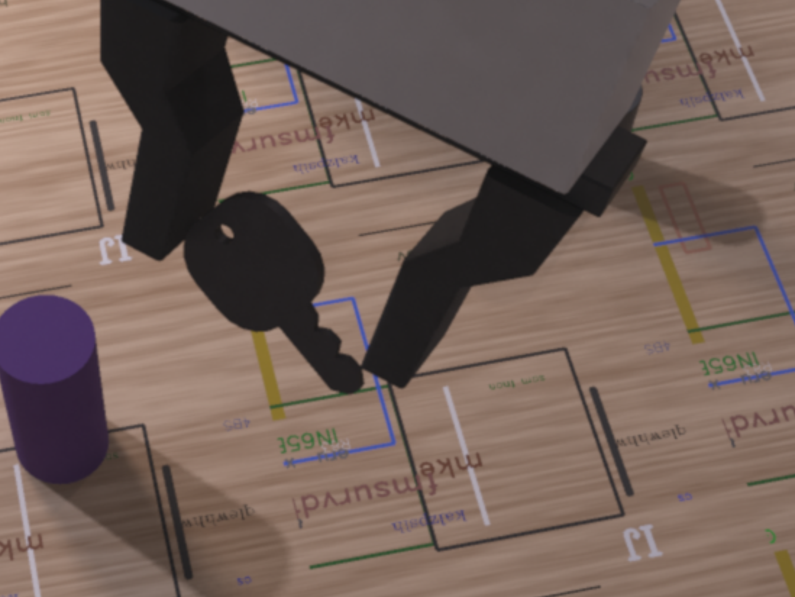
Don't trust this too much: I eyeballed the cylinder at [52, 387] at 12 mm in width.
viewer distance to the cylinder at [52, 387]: 626 mm
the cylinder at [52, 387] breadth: 35 mm
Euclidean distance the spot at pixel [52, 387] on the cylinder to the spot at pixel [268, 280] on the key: 291 mm
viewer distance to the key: 343 mm
